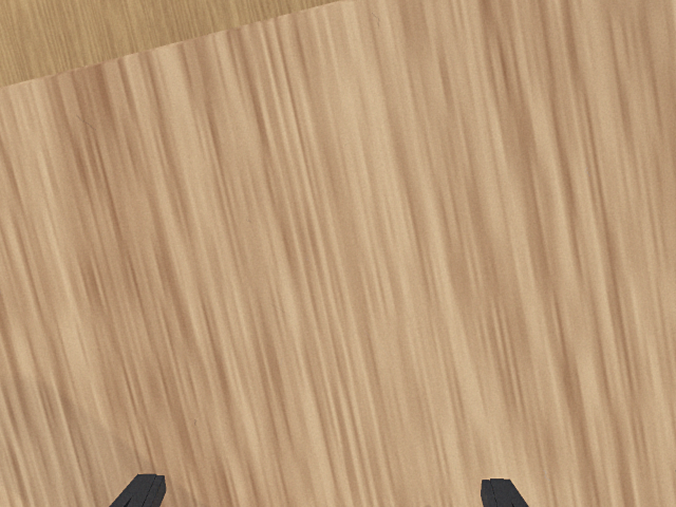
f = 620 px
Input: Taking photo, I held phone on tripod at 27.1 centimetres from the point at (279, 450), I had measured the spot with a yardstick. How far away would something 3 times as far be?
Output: 81.3 centimetres
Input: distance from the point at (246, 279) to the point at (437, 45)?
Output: ~12.1 centimetres
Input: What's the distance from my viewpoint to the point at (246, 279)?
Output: ~26.1 centimetres
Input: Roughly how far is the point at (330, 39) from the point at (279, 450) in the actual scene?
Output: ~17.3 centimetres
